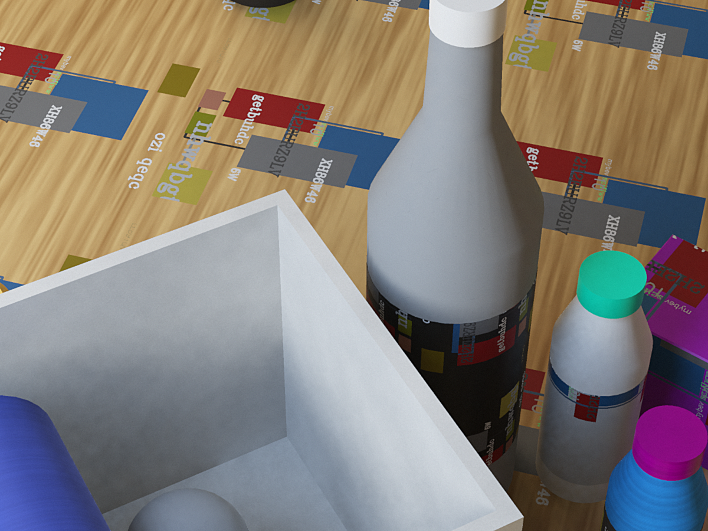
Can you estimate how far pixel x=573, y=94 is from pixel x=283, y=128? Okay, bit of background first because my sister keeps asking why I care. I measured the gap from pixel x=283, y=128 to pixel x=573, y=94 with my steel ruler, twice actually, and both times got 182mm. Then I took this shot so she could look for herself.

182mm.

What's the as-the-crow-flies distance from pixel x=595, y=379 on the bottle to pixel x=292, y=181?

Approximately 289mm.

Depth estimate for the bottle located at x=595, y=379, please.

Approximately 798mm.

